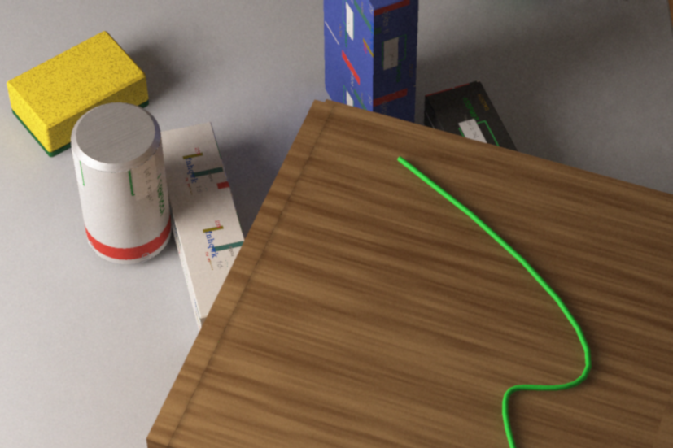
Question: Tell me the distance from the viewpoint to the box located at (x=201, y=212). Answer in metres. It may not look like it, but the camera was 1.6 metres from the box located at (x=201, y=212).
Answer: 1.6

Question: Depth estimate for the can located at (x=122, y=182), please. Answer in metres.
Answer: 1.53

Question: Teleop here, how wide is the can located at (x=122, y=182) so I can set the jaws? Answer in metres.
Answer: 0.06

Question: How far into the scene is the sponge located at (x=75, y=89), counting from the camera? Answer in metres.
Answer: 1.67

